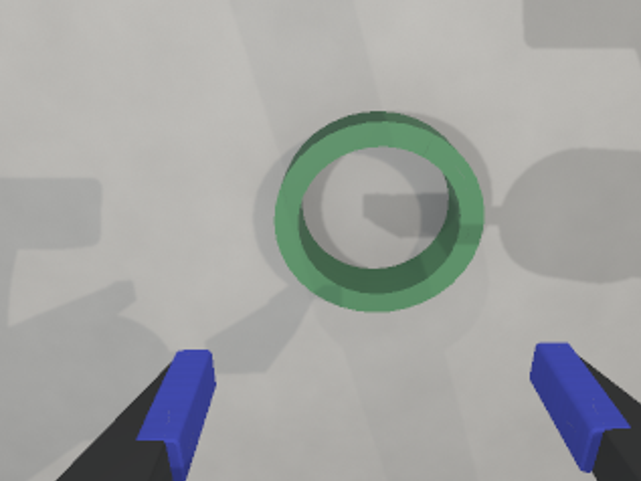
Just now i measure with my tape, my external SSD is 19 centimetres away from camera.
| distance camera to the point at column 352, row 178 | 22 centimetres. |
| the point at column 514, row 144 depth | 20 centimetres. |
